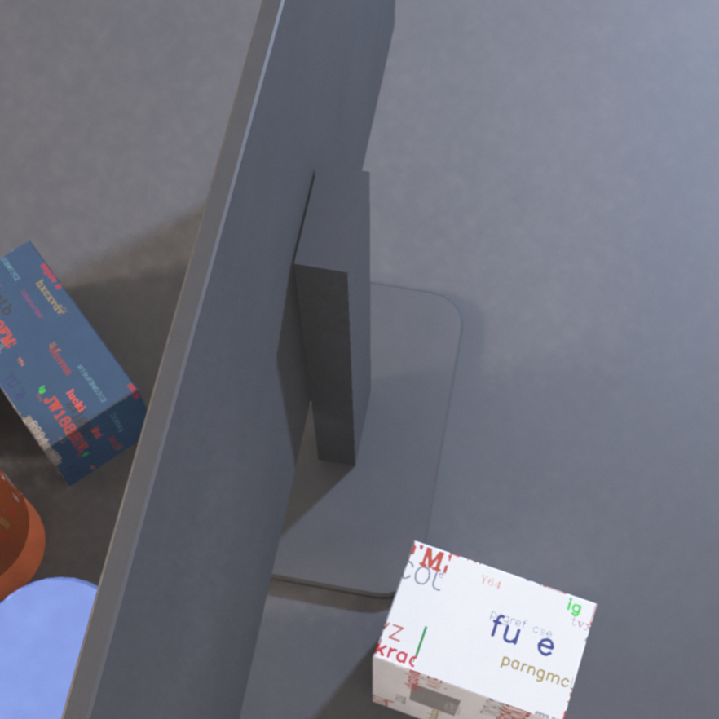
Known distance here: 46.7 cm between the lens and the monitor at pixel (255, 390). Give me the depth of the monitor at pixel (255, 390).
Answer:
46.7 cm.
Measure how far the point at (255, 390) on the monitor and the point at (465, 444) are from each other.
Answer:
28.7 cm.
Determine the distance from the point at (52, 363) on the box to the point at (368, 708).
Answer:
26 cm.
